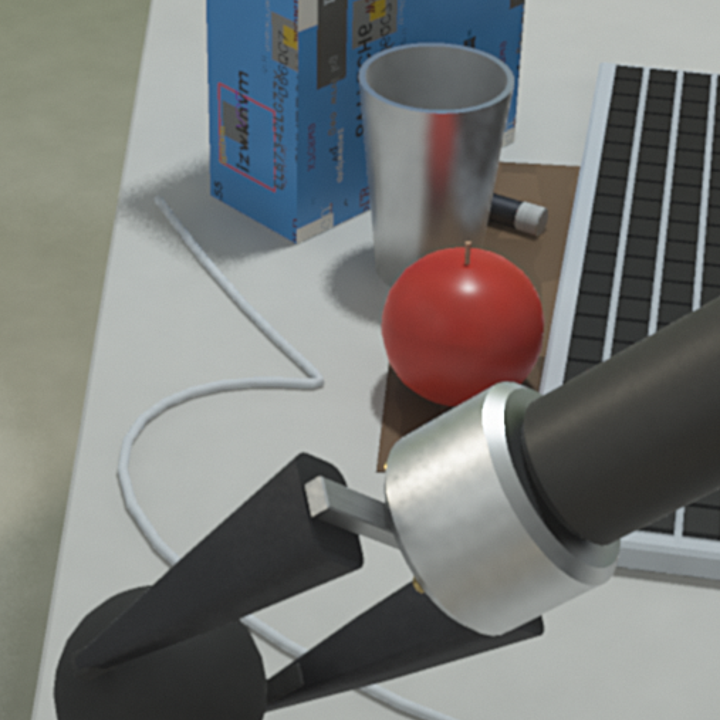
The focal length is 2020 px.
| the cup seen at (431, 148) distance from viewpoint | 0.922 meters |
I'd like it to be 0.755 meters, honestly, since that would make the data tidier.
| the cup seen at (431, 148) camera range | 0.922 meters |
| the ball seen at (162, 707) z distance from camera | 0.558 meters |
